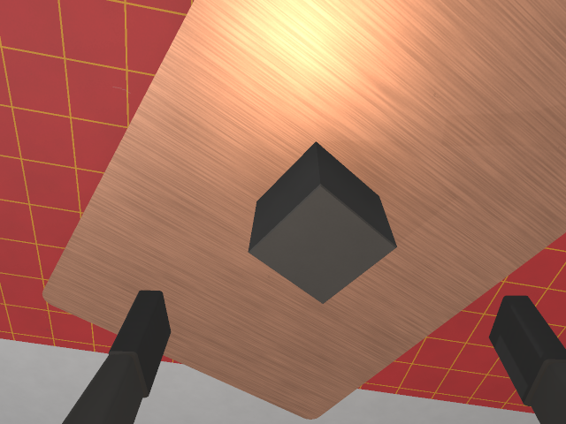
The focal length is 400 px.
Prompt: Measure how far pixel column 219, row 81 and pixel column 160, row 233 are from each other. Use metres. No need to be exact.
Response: 0.11 metres

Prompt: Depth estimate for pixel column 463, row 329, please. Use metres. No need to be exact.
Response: 0.32 metres

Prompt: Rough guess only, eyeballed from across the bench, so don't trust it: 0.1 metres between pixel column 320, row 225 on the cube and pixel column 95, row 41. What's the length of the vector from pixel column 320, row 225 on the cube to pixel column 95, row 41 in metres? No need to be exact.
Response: 0.15 metres

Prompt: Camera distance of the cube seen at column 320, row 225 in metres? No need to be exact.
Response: 0.2 metres

